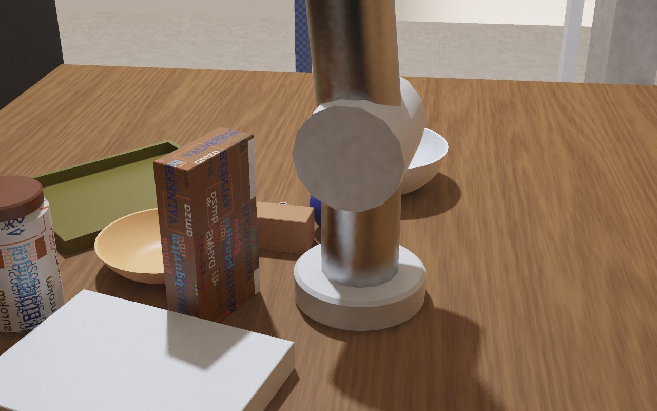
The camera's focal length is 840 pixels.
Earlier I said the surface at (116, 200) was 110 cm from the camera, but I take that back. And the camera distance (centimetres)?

106.5

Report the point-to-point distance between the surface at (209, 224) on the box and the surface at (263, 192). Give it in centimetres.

32

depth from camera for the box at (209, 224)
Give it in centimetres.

77.3

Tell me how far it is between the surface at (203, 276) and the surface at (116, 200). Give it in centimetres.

32.7

